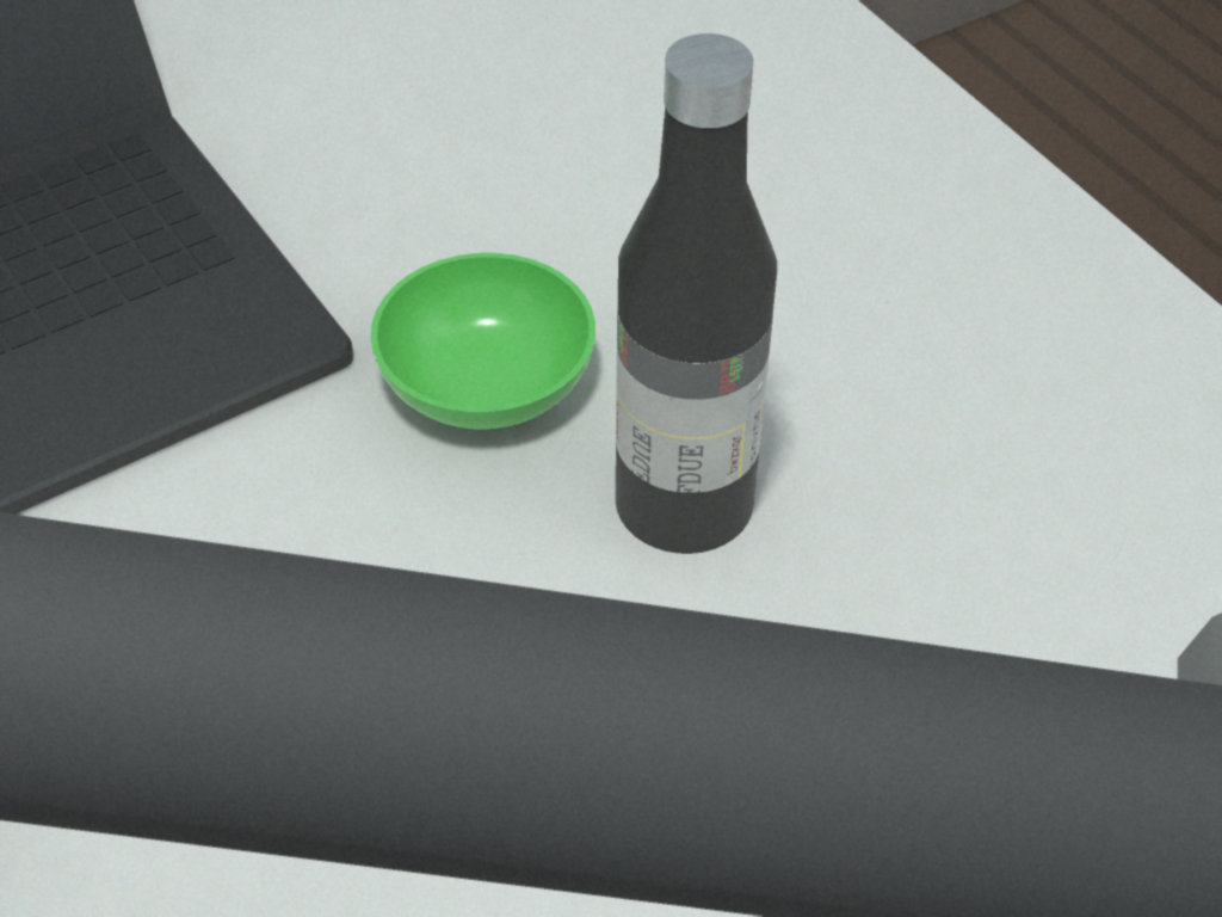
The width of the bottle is 5.8 cm.
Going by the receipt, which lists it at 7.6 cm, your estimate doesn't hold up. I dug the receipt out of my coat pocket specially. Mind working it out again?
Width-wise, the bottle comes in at 7.6 cm.
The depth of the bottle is 89.3 cm.
